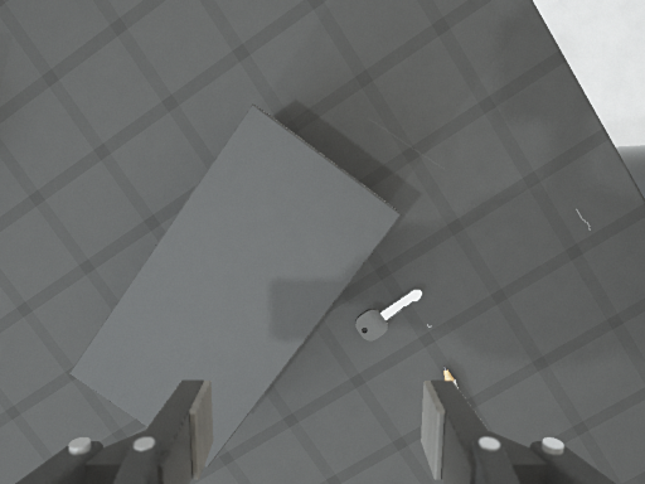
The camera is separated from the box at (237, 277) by 25 centimetres.
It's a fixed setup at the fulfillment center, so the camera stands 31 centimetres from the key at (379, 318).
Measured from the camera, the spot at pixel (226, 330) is 25 centimetres away.
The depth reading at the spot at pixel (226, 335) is 25 centimetres.
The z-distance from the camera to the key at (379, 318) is 31 centimetres.
